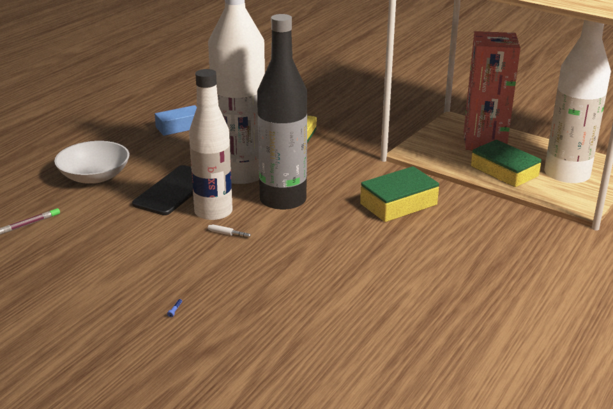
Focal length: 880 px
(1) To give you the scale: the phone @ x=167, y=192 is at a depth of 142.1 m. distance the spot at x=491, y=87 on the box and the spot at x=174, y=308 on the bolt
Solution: 67.9 centimetres.
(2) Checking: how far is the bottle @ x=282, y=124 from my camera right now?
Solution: 131.8 centimetres.
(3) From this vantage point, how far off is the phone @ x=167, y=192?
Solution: 142.1 m can't be right. It looks like about 142.1 centimetres.
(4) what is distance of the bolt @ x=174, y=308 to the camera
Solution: 115.8 centimetres.
